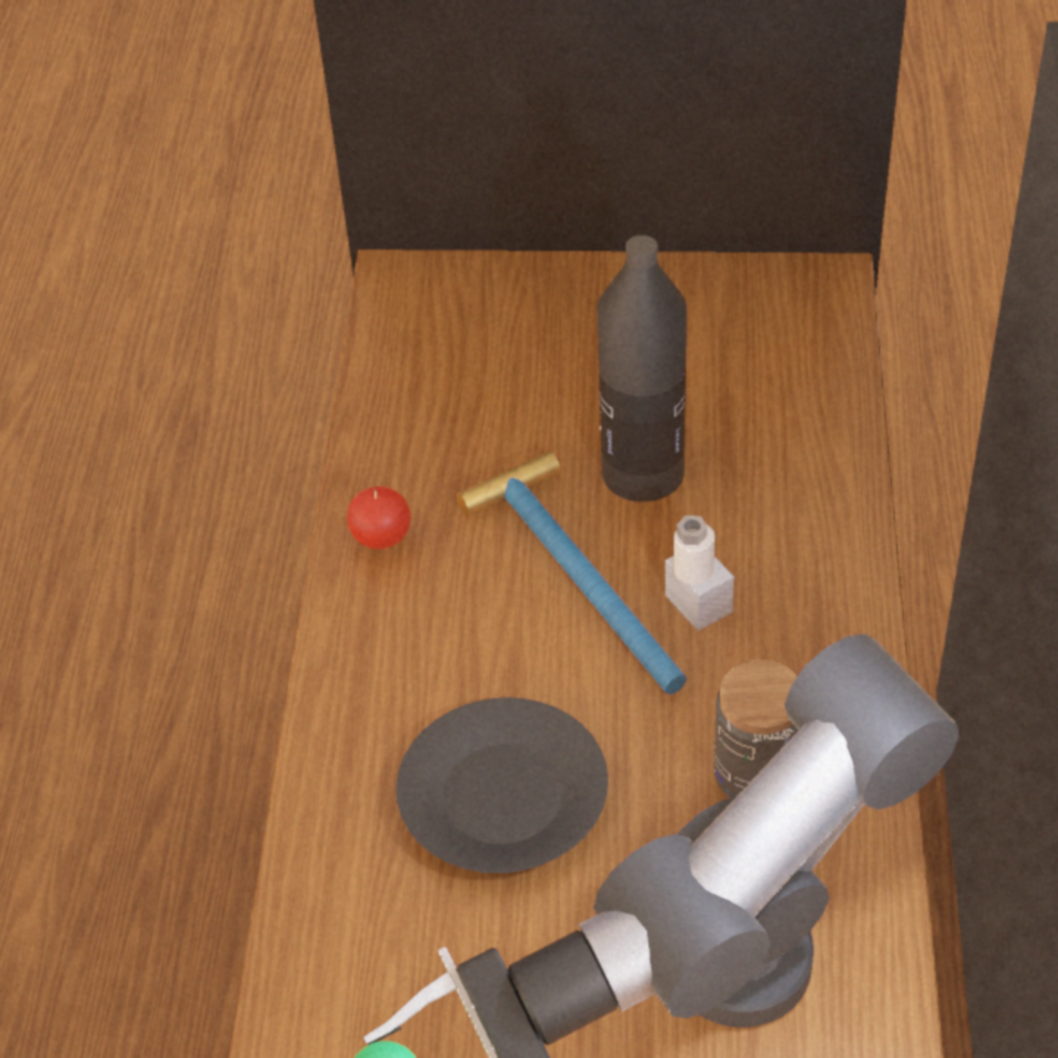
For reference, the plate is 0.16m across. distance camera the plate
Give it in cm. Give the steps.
True size ≈ 16.0 cm, as given
Endpoints: (397, 785), (607, 785)
Apparent size = 607 − 397 = 210 px
Focal length ≈ 2080 px
Distance from the camera = focal length × true size ÷ apparent size = 2080 × 16.0 ÷ 210 = 158.5 cm
